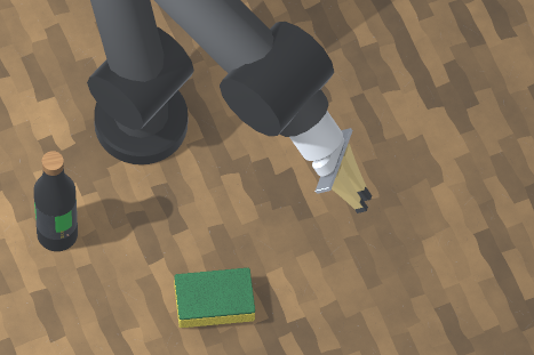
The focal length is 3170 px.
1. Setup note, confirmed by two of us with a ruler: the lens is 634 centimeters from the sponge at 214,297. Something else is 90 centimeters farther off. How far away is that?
724 centimeters
